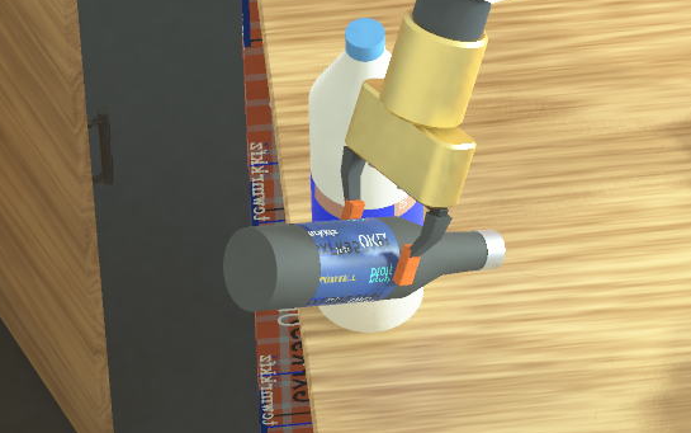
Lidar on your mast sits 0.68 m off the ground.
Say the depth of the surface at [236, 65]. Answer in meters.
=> 5.3 m
